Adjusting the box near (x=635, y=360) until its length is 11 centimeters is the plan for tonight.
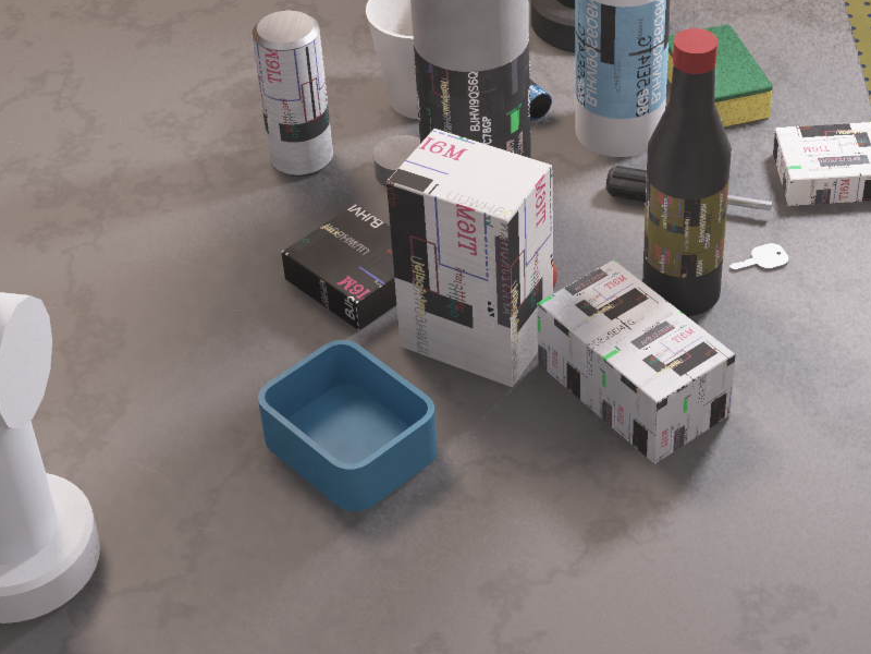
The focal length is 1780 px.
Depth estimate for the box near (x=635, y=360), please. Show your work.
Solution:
True span: about 14.5 cm
Edges: (558, 291), (713, 425)
Apparent span = sqrt((713 - 558)^2 + (425 - 291)^2) = 205 px
Depth = focal length * true span / apparent span = 1780 * 14.5 / 205 = 125.9 cm
